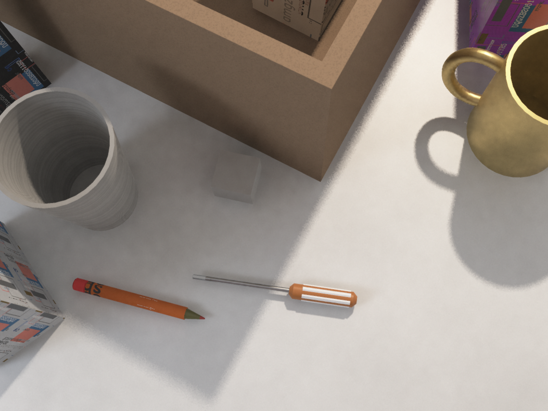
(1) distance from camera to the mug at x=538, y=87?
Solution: 512 mm
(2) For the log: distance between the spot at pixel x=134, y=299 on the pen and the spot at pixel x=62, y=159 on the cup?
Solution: 121 mm
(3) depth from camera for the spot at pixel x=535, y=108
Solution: 522 mm
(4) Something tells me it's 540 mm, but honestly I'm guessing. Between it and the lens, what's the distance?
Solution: 522 mm
